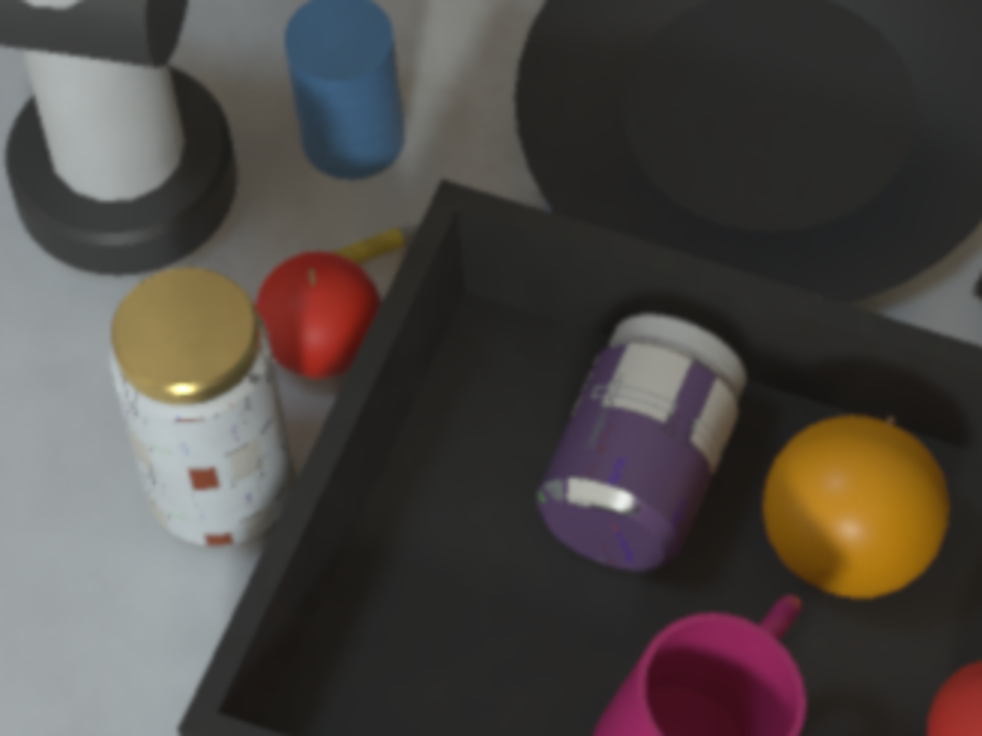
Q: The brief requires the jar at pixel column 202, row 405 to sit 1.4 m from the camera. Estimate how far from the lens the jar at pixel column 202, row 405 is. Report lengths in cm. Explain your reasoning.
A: Physical size ≈ 6.8 cm
Edges: (127, 426), (277, 385)
Size in the image = sqrt((277 - 127)^2 + (426 - 385)^2) = 156 px
Focal length ≈ 3720 px
Distance from the camera = focal length * physical size / size in the image = 3720 * 6.8 / 156 = 162.2 cm
